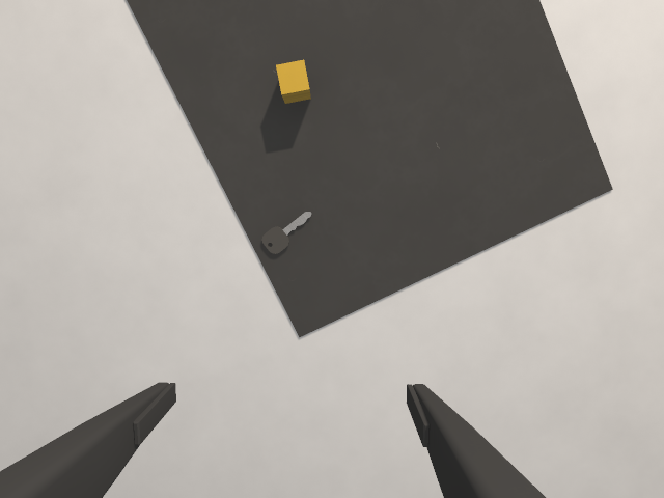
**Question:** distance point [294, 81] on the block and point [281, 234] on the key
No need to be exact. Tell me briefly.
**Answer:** approx 0.13 m

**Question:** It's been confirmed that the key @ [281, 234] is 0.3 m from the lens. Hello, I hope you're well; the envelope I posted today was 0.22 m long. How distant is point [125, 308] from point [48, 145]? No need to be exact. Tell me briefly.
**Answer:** Straight line: 0.15 m.

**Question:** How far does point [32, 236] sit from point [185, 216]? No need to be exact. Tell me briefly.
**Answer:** Straight line: 0.14 m.

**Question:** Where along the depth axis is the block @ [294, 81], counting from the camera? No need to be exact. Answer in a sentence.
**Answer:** The camera is 0.27 m from the block @ [294, 81].

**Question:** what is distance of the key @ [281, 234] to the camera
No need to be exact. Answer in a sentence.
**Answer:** The camera is 0.3 m from the key @ [281, 234].

